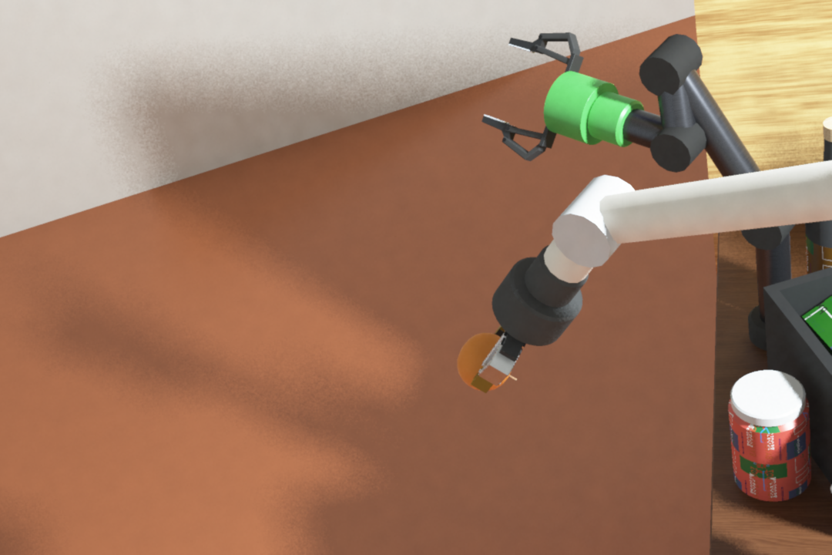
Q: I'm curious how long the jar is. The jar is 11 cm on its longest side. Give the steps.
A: Actual size = 11.0 cm (your figure)
There's nothing to calculate: the length is 11.0 cm.
